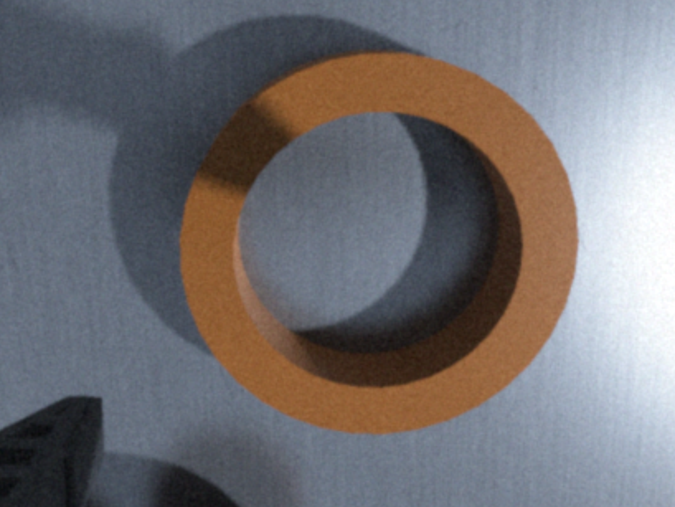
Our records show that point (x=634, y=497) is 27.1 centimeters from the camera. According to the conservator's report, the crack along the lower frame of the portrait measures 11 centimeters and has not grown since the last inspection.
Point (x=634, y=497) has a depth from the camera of 27.1 centimeters.
